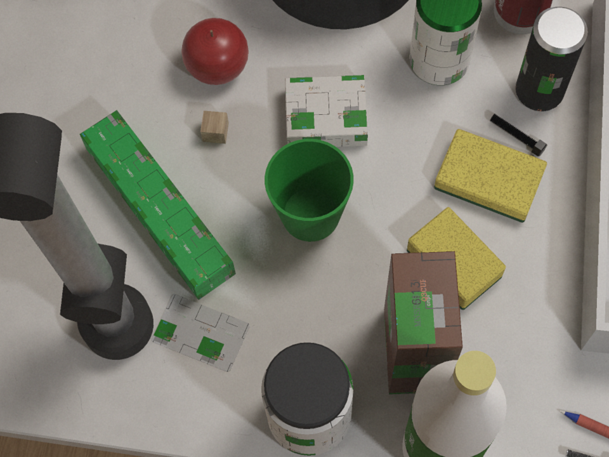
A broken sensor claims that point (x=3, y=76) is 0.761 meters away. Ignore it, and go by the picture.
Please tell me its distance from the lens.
approx. 1.325 meters
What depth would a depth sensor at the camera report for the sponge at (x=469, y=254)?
approx. 1.204 meters
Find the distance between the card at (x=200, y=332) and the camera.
approx. 1.215 meters
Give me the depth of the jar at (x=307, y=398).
approx. 1.058 meters
